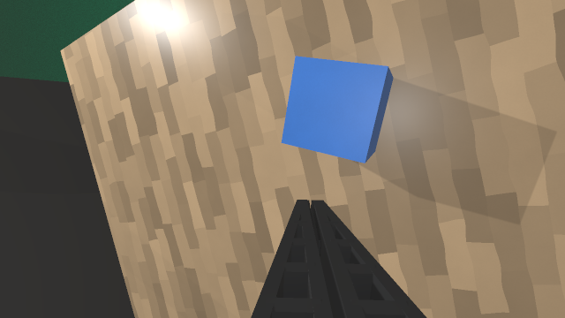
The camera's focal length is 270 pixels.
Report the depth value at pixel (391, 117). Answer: 21.3 centimeters.
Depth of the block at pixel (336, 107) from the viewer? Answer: 17.2 centimeters.
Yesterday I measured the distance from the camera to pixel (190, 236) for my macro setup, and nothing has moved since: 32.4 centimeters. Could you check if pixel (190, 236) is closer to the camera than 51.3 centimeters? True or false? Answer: True.
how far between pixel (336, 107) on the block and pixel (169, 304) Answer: 34.3 centimeters.
